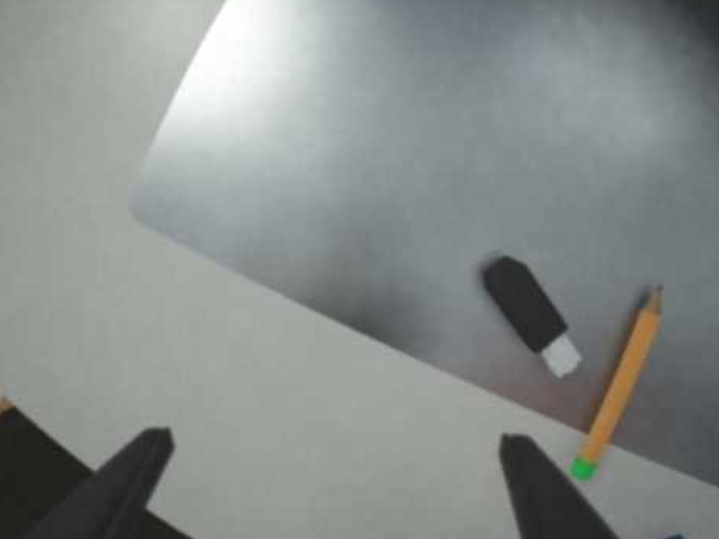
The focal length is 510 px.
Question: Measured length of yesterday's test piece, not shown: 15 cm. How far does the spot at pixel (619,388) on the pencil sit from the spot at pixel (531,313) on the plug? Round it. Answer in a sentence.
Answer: Between the spot at pixel (531,313) on the plug and the spot at pixel (619,388) on the pencil, the distance is 5 cm.

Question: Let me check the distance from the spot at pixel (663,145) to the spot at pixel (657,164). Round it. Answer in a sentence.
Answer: From the spot at pixel (663,145) to the spot at pixel (657,164) it is 1 cm.

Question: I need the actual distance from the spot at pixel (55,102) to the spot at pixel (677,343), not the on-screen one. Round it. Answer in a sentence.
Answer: The 3D distance between the spot at pixel (55,102) and the spot at pixel (677,343) comes to 30 cm.

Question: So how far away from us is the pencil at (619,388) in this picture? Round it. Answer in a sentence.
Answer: The pencil at (619,388) is at a depth of 19 cm.

